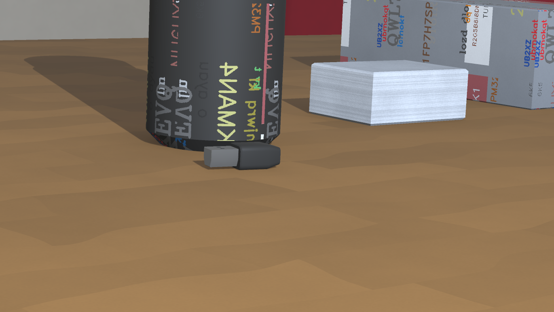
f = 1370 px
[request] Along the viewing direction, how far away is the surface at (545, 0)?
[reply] approximately 3686mm
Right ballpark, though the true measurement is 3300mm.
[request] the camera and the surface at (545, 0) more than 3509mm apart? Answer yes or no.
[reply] no
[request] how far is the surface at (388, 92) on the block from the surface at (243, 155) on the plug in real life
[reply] approximately 154mm
